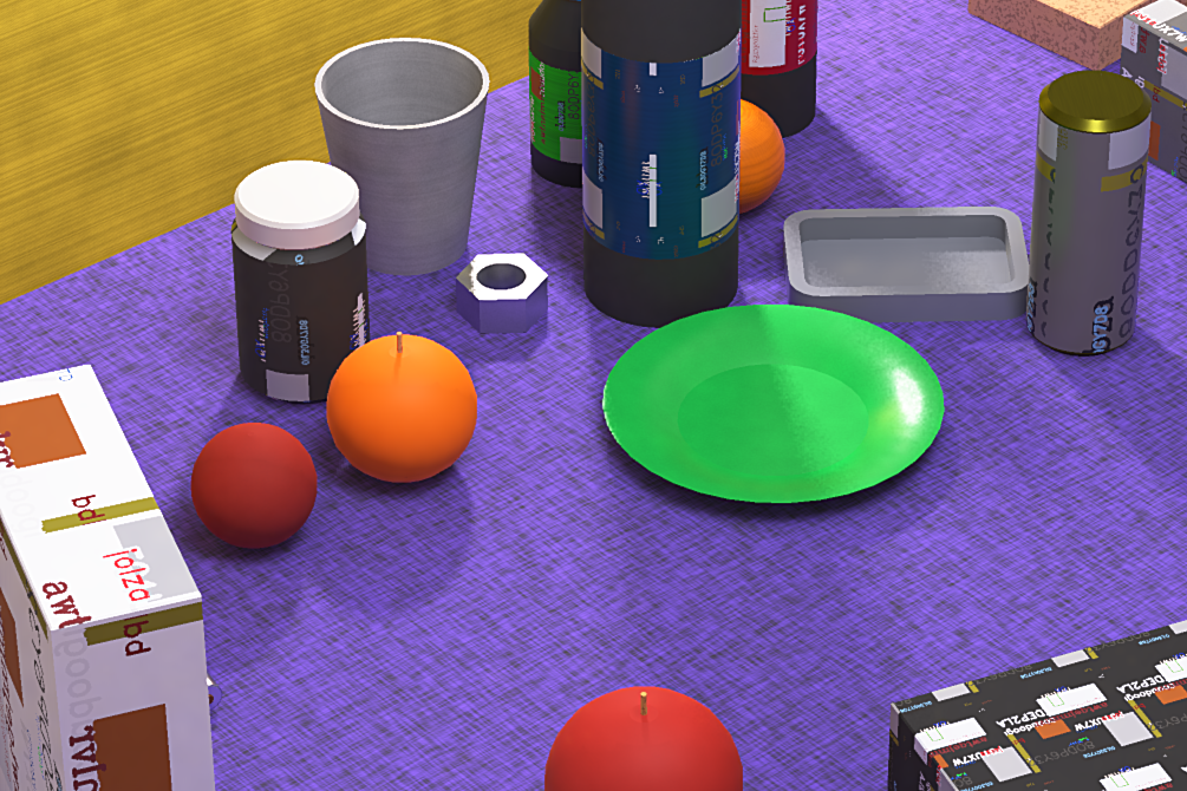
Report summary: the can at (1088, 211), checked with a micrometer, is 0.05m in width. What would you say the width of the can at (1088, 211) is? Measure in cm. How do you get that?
Real size = 5.0 cm, as given
Answer: 5.0 cm
